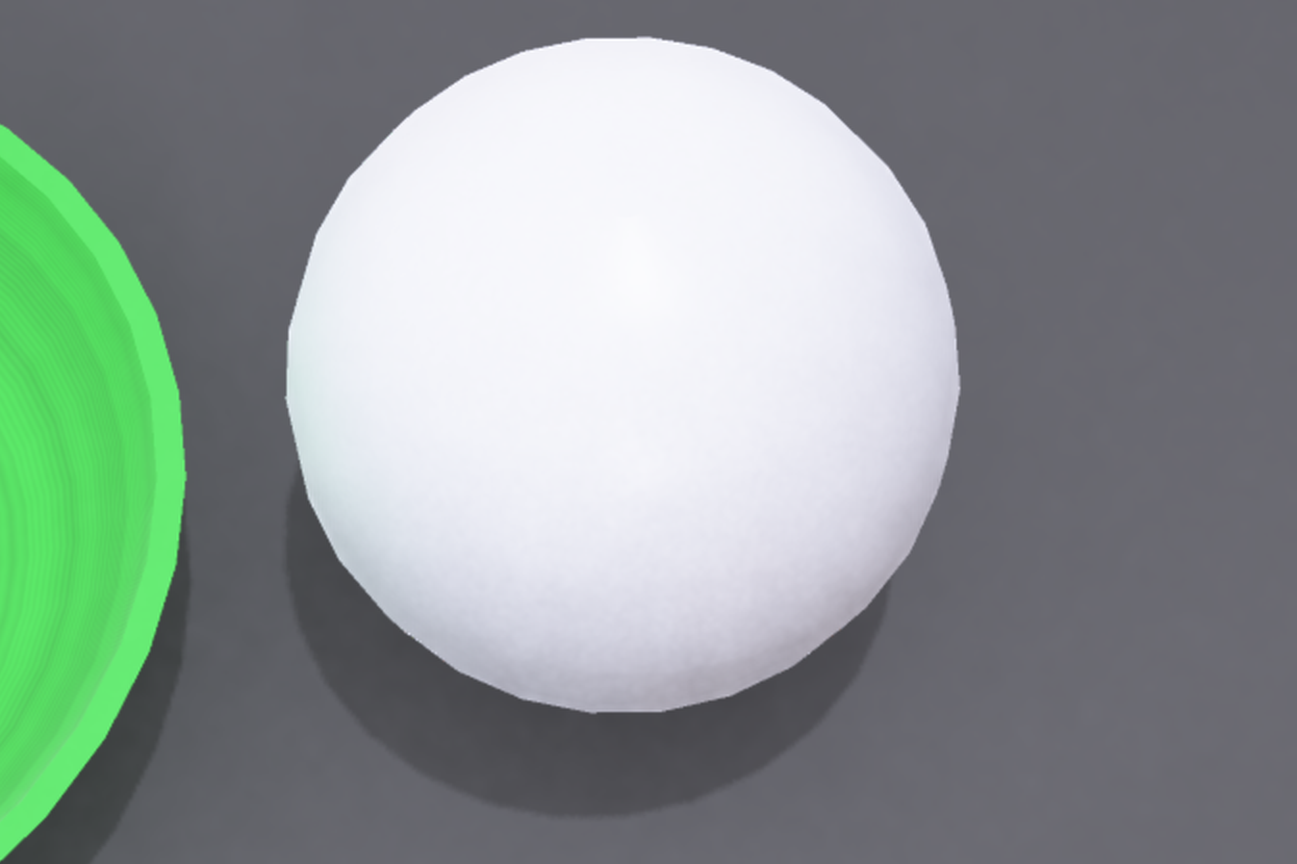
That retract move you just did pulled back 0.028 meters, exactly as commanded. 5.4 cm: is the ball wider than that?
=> Yes
